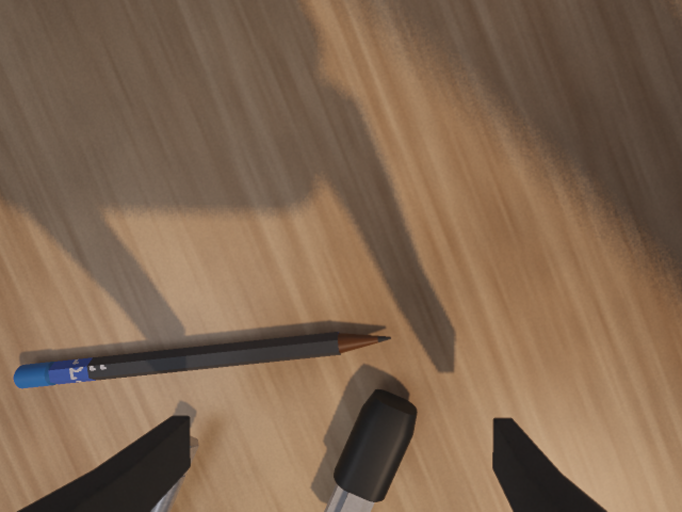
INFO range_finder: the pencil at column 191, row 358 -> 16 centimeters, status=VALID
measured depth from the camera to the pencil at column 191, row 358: 16 centimeters.
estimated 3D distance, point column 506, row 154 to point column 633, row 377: 9 centimeters.
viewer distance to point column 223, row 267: 16.5 centimeters.
